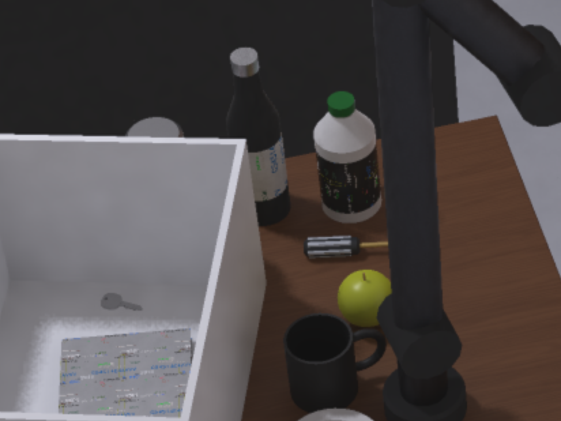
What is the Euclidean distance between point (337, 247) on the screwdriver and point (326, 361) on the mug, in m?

The distance from point (337, 247) on the screwdriver to point (326, 361) on the mug is 0.24 m.

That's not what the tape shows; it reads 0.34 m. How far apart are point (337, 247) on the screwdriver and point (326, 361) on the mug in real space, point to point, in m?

As the crow flies, point (337, 247) on the screwdriver to point (326, 361) on the mug is 0.34 m.

